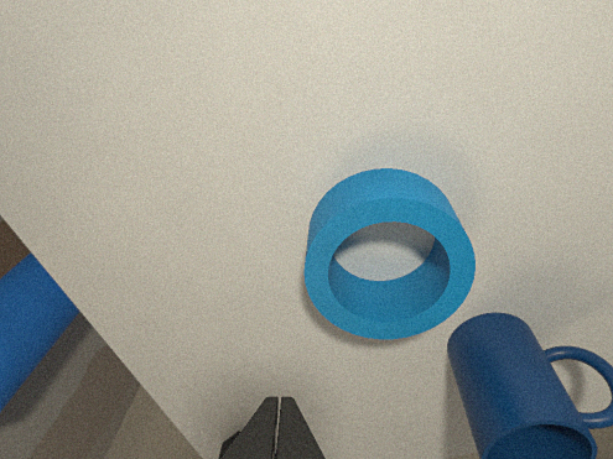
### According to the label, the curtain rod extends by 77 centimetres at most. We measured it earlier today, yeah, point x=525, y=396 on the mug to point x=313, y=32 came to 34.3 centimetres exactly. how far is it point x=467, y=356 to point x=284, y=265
20.3 centimetres

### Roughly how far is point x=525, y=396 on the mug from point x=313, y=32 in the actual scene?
34.3 centimetres

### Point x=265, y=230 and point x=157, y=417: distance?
237.5 centimetres

